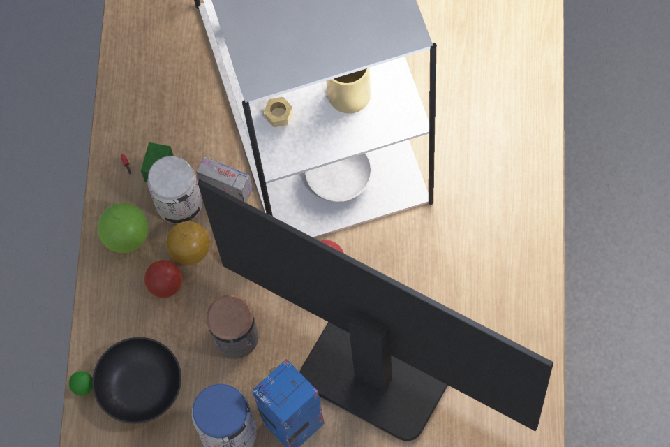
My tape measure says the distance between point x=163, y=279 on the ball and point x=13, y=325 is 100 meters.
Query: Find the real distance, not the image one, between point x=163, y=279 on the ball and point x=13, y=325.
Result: About 1 meter, going by the photo. Is 100 meters a typo?
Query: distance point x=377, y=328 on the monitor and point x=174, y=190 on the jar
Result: around 0.47 meters
